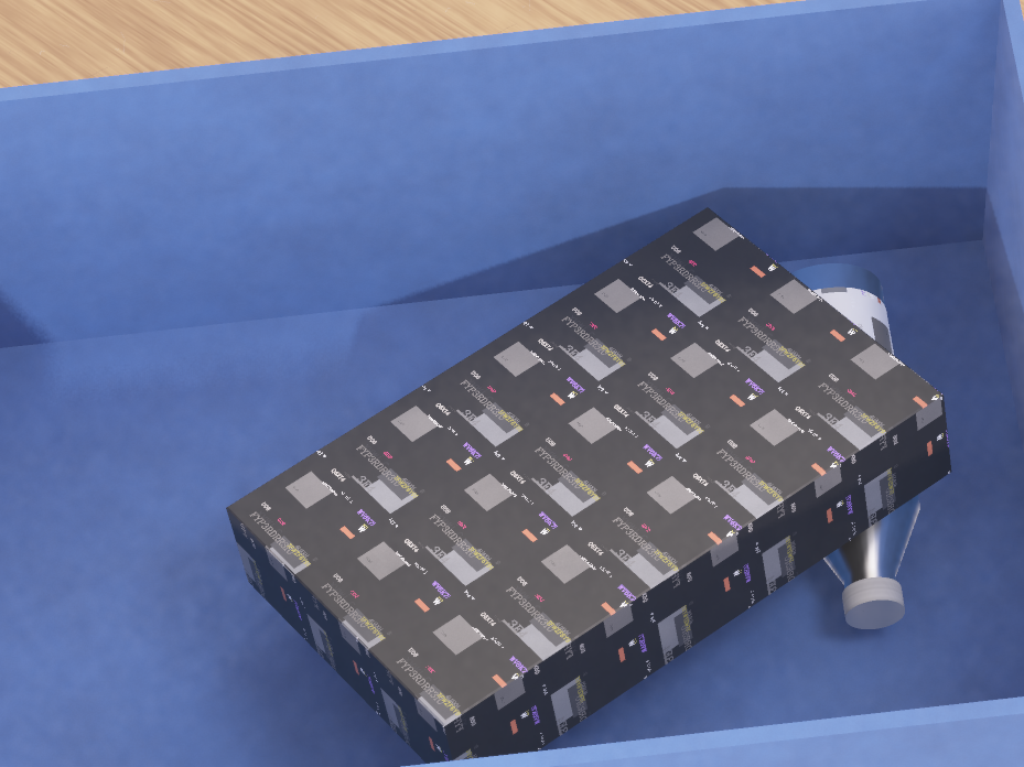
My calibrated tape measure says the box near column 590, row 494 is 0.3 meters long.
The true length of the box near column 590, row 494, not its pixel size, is 0.3 meters.
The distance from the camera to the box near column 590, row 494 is 1.8 meters.
